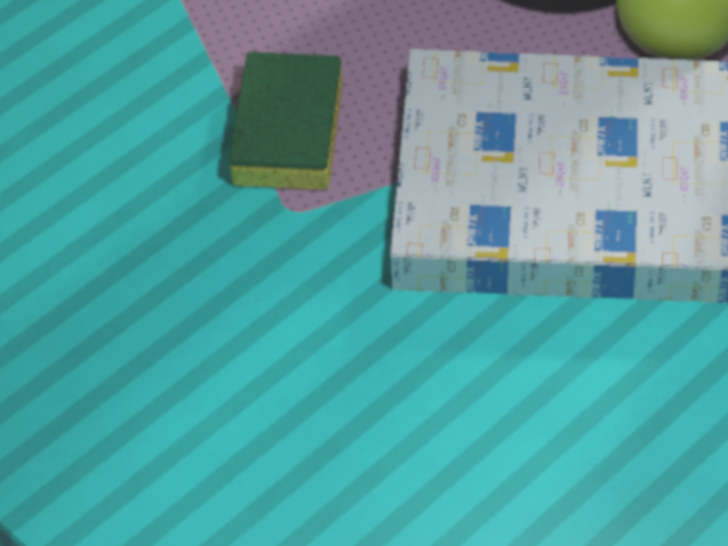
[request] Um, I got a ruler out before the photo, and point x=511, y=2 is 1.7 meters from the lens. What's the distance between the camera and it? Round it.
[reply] 1.7 meters.
